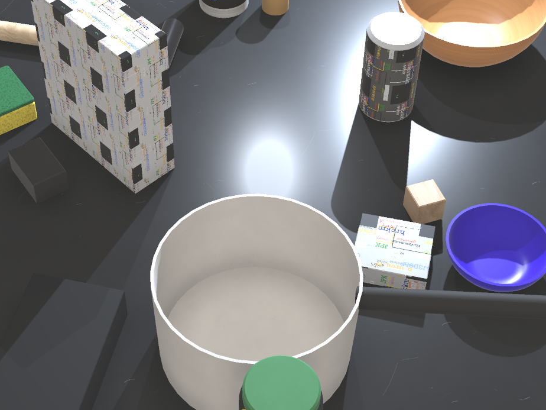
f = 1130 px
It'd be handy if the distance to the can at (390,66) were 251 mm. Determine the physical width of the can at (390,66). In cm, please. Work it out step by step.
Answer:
Distance ≈ 130.9 cm
Edge pixels: (363, 62), (418, 71)
Span in pixels = √((418 - 363)² + (71 - 62)²) = 56 px
True span = distance × span in pixels / focal length = 130.9 × 56 / 1130 = 6.5 cm
